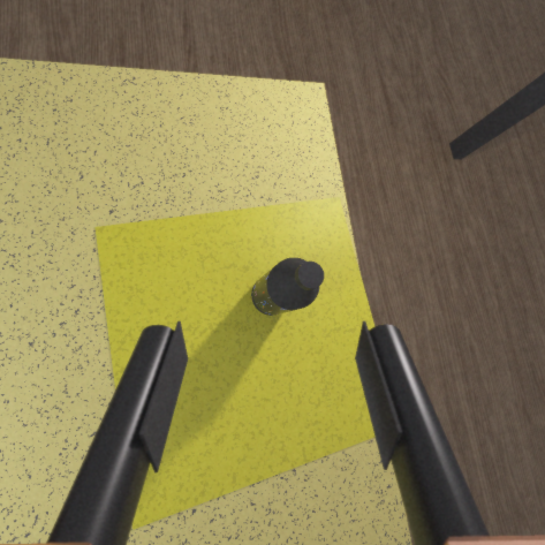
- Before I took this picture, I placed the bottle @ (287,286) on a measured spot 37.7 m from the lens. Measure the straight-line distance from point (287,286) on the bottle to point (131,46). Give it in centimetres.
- 173.4cm
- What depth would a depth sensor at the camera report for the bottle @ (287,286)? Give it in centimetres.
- That 37.7 m doesn't fit this picture. I'd estimate 37.7cm.
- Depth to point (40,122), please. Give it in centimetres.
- 49.7cm
